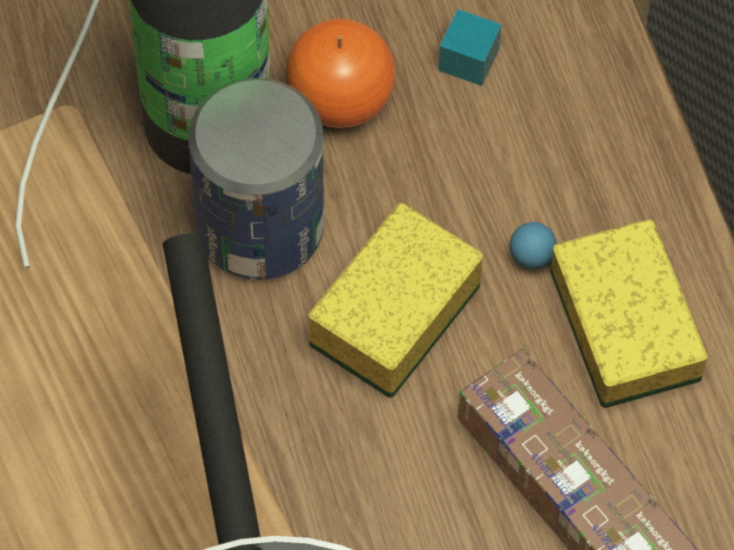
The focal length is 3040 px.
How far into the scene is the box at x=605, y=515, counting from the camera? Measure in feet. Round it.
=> Approximately 5 feet.
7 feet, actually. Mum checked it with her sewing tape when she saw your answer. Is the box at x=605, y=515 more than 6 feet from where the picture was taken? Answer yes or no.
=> Yes.
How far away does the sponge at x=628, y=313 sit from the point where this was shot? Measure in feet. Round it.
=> Approximately 7 feet.
